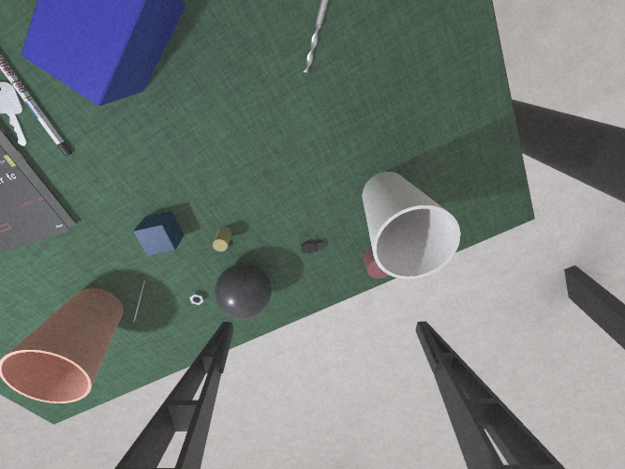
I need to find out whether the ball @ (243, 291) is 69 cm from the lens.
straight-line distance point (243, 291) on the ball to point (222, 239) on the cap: 6 cm
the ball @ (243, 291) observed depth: 35 cm
